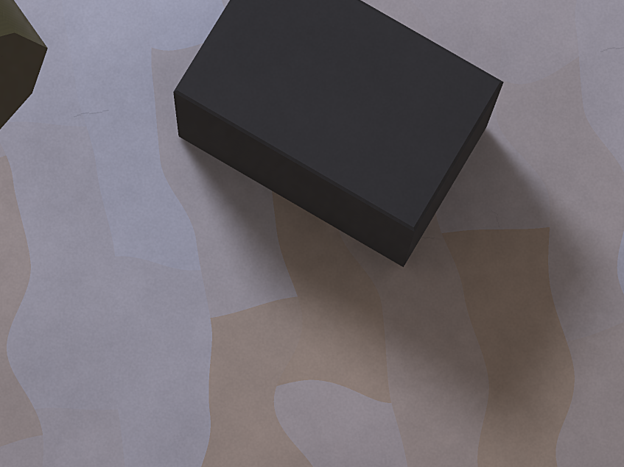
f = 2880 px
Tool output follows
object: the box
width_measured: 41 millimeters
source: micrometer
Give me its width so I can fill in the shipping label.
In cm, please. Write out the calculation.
True size ~ 4.1 cm (your figure)
Answer: 4.1 cm
